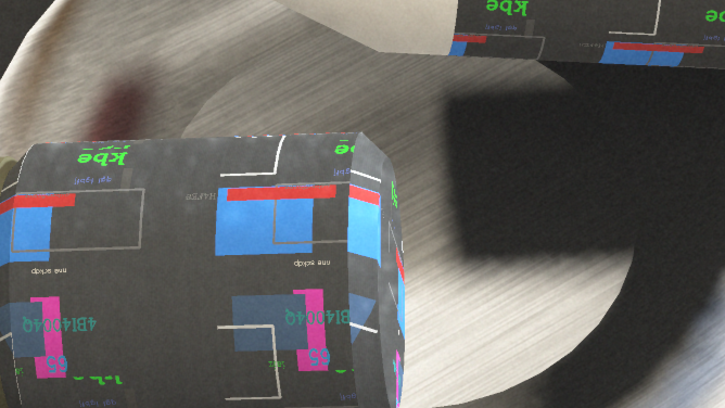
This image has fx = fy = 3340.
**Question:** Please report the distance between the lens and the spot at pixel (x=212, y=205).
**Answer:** Looks like 76.3 cm.

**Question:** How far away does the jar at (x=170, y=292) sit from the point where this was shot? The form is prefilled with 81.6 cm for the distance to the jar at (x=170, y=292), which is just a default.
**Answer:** 75.8 cm.

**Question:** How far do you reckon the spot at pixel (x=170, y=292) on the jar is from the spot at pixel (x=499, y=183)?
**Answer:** Close to 15 cm.

